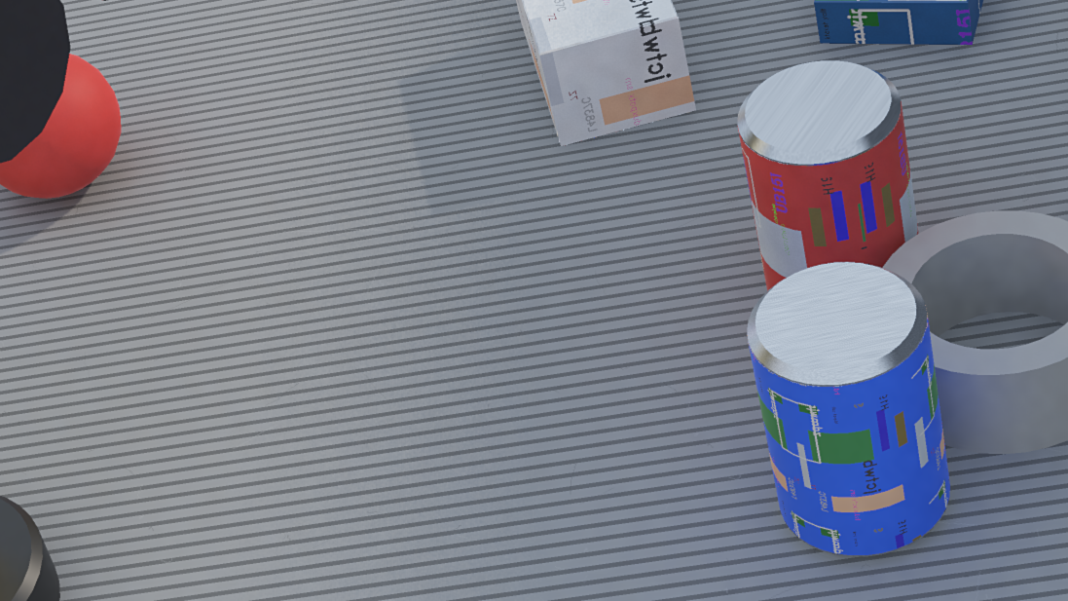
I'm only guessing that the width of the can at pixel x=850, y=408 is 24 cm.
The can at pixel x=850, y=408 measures 7 cm across.
